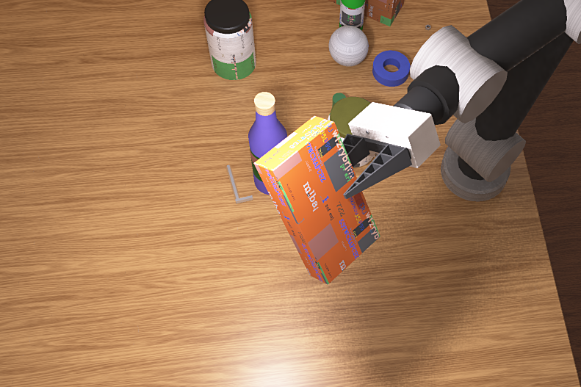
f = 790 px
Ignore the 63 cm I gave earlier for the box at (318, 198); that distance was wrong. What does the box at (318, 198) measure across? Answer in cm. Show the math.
Depth ≈ 92.9 cm
Edges: (282, 219), (351, 184)
Size in pixels = sqrt((351 - 282)^2 + (219 - 184)^2) = 77 px
Physical size = depth * size in pixels / focal length = 92.9 * 77 / 790 = 9.1 cm
